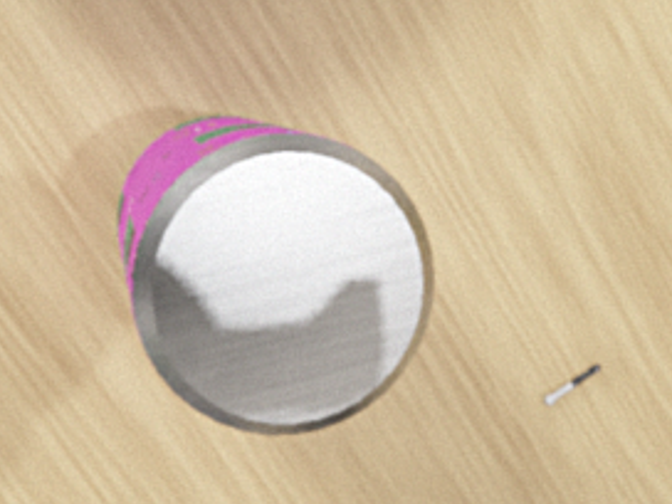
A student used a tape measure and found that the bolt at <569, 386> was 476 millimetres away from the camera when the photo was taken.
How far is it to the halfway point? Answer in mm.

238 millimetres

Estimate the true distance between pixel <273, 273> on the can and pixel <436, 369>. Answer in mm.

192 millimetres

